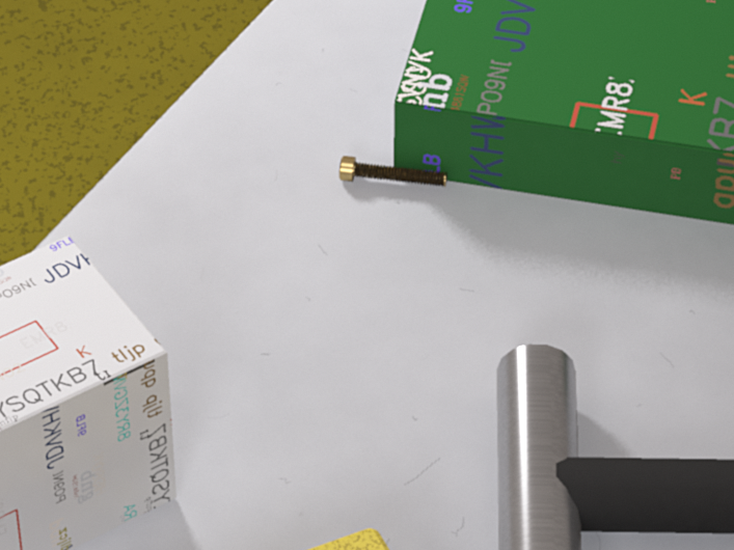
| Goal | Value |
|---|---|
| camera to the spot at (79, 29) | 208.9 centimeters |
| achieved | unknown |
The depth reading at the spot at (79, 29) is 252.2 centimeters.
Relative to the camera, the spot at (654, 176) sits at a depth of 120.2 centimeters.
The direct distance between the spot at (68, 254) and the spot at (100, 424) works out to 6.2 centimeters.
